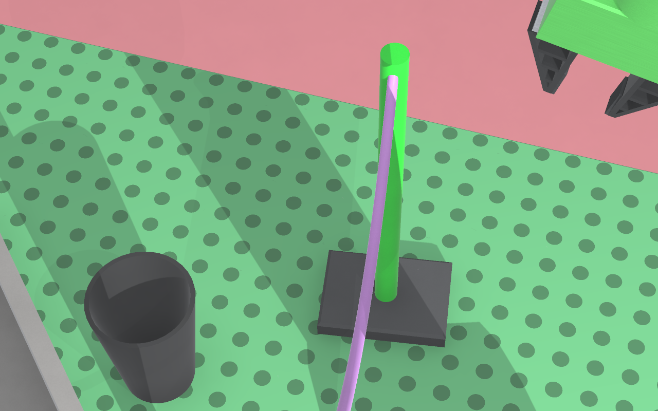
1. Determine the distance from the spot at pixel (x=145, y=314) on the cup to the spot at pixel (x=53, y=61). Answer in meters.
0.273 m
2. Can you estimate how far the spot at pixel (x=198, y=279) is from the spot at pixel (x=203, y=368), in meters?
0.07 m
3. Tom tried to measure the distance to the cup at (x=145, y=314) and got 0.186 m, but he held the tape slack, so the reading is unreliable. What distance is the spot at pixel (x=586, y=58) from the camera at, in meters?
2.15 m
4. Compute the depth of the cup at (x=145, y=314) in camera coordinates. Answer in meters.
0.848 m
